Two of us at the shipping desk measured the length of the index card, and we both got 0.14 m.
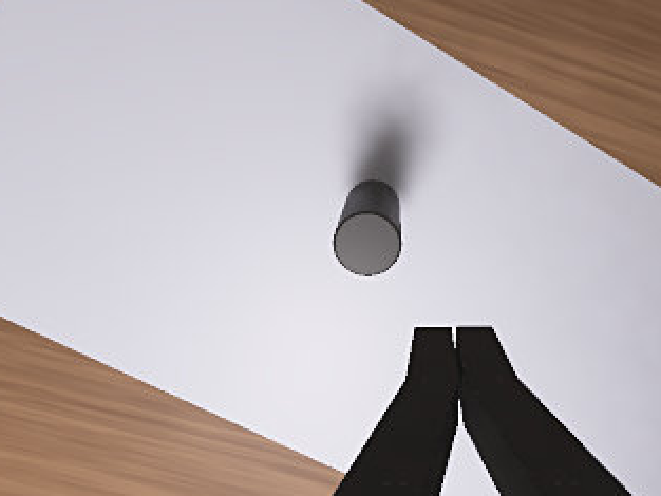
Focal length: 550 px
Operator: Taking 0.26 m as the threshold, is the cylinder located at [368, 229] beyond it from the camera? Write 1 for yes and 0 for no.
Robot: 0
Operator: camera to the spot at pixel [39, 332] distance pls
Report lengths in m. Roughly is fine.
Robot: 0.31
